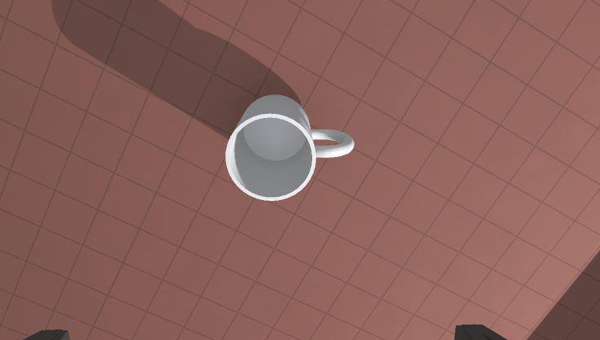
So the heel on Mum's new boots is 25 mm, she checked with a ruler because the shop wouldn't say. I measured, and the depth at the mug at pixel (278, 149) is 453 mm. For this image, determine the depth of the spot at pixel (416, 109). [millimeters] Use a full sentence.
The camera sees the spot at pixel (416, 109) at a depth of 448mm.
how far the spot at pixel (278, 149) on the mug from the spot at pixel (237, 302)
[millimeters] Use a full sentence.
From the spot at pixel (278, 149) on the mug to the spot at pixel (237, 302) it is 192mm.
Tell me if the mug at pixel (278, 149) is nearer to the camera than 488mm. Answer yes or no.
yes
